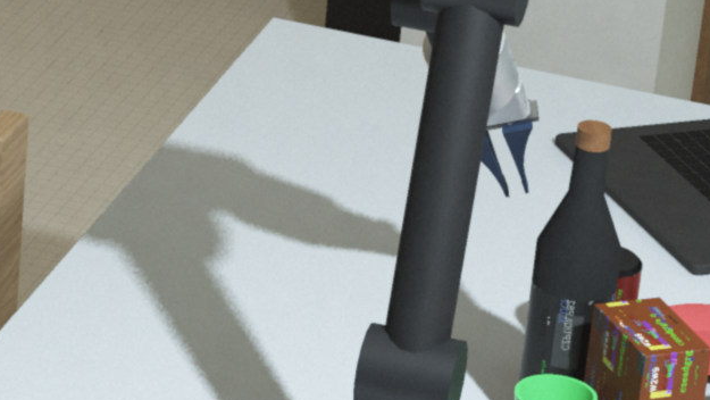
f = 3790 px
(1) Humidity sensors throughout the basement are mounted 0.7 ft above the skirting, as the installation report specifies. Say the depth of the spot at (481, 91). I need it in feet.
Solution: 10 ft
